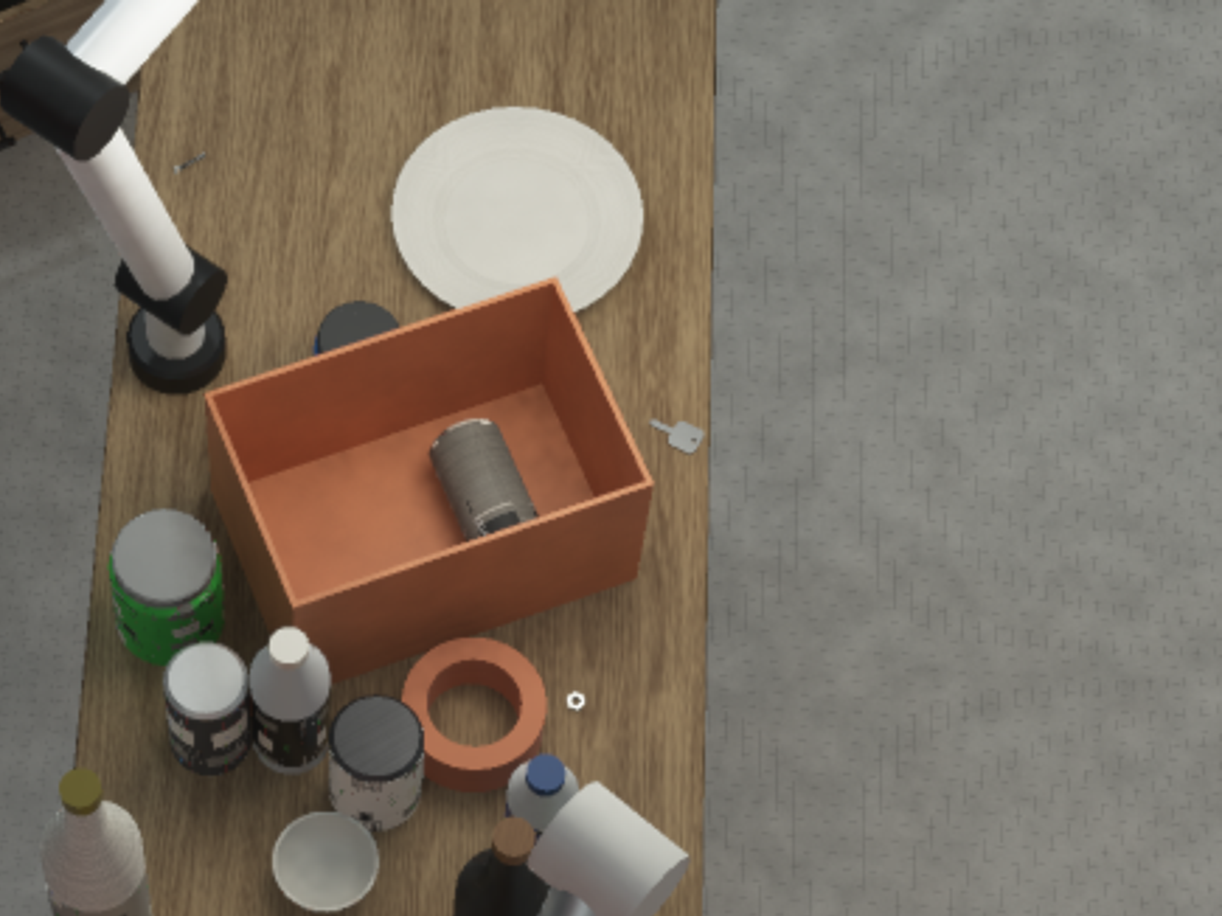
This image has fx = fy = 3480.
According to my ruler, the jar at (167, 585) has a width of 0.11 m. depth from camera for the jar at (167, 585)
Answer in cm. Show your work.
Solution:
Physical size = 11.0 cm (your figure)
Opposite edges: (114, 591), (220, 582)
Size in pixels = √((220 - 114)² + (591 - 582)²) = 106 px
Distance from the camera = focal length × physical size / size in pixels = 3480 × 11.0 / 106 = 361.1 cm
